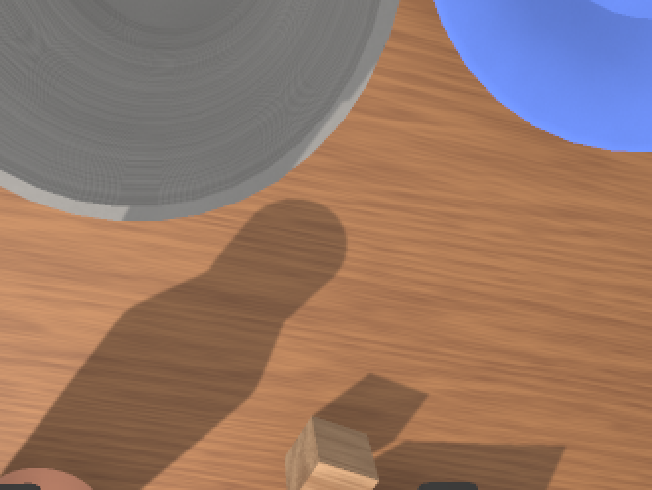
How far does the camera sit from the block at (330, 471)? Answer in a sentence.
The block at (330, 471) has a depth from the camera of 10.8 in.
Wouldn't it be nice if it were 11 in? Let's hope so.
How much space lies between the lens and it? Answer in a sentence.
The block at (330, 471) is at a depth of 10.8 in.
